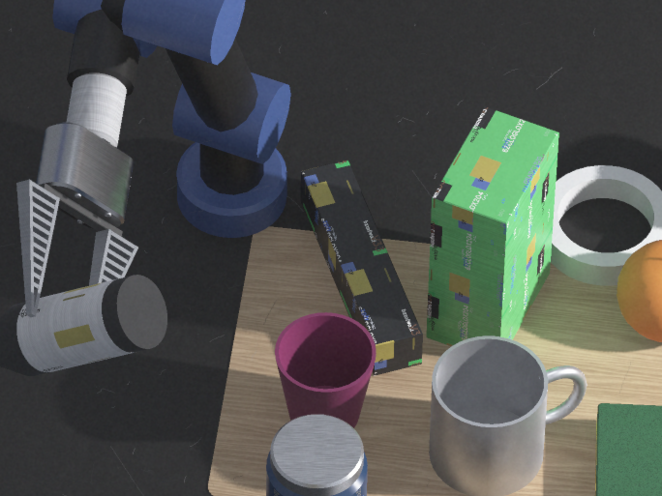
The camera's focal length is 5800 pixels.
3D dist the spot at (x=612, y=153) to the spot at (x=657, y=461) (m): 0.33
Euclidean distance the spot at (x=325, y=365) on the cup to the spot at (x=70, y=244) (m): 0.25
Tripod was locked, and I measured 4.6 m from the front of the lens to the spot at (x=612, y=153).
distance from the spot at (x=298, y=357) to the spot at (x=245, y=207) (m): 0.16
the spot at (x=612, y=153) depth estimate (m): 4.6
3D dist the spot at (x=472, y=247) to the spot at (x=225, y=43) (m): 0.26
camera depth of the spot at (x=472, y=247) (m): 4.37
